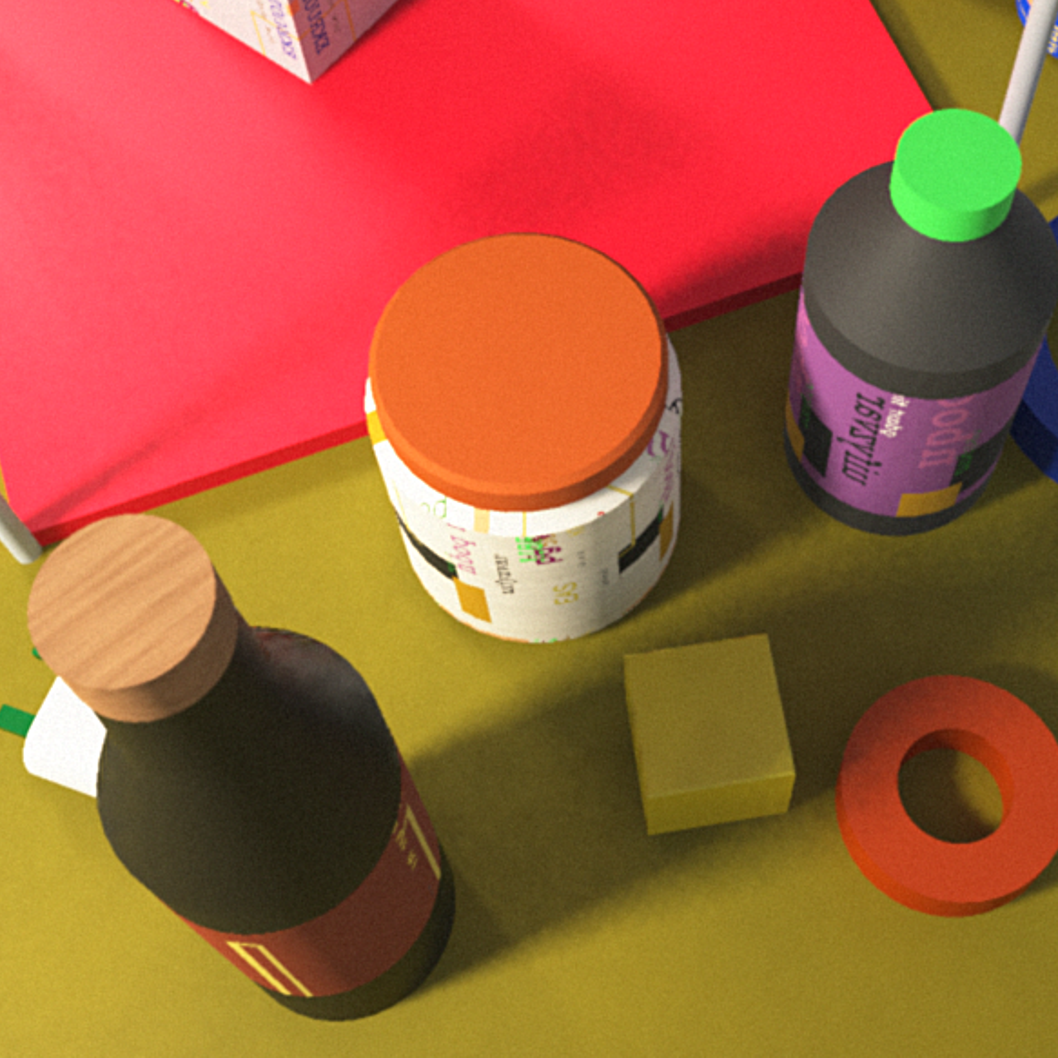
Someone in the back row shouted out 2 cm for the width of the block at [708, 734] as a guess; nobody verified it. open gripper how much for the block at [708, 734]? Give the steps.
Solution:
Depth ≈ 47.2 cm
Edges: (633, 745), (783, 720)
Apparent size = √((783 - 633)² + (745 - 720)²) = 152 px
Focal length ≈ 1780 px
True size = depth × apparent size / focal length = 47.2 × 152 / 1780 = 4.0 cm
